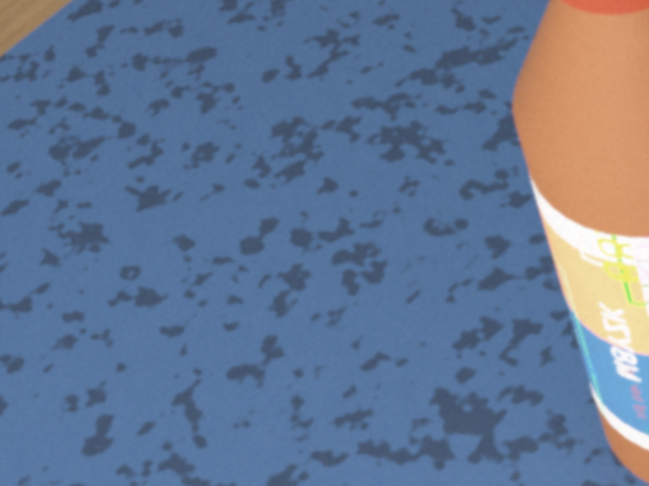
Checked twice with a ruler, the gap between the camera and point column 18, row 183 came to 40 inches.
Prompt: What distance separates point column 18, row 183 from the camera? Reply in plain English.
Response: Point column 18, row 183 has a depth from the camera of 40 inches.

